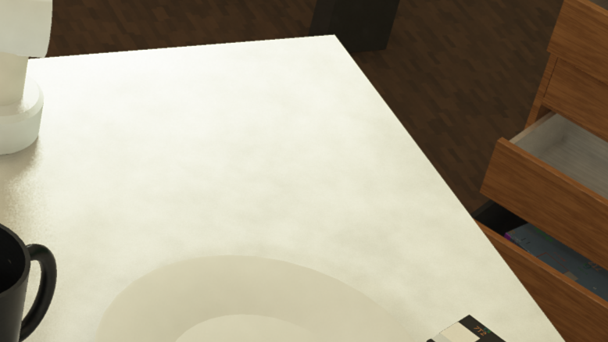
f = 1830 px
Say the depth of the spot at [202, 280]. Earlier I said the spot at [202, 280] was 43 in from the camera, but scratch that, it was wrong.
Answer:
Close to 47.9 in.
